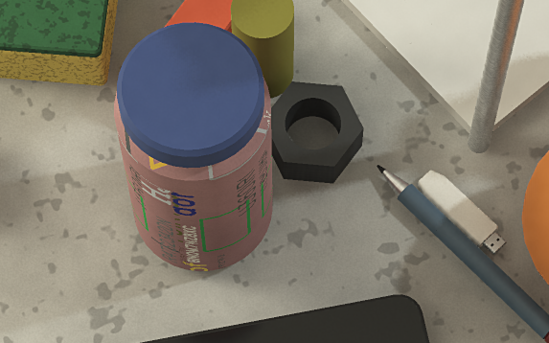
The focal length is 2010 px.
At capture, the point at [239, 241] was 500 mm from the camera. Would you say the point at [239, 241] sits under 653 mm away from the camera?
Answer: Yes
